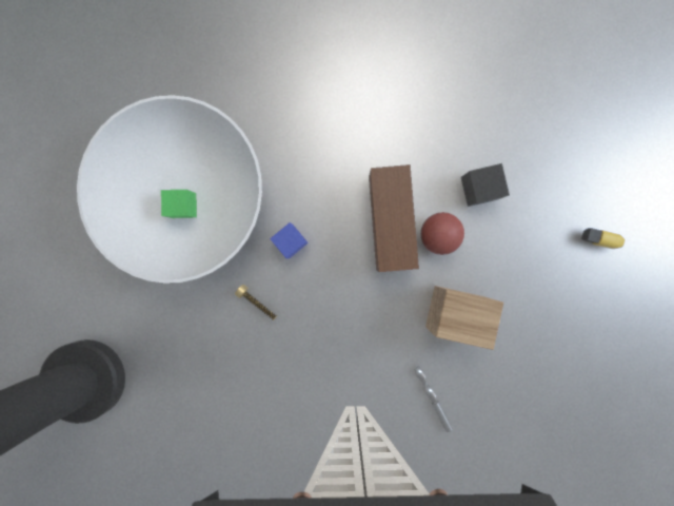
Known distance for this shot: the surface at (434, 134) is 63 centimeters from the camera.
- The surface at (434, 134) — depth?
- 63 centimeters.
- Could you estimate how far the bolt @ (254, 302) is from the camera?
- Around 62 centimeters.
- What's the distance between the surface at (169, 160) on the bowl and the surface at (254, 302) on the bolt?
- Around 25 centimeters.
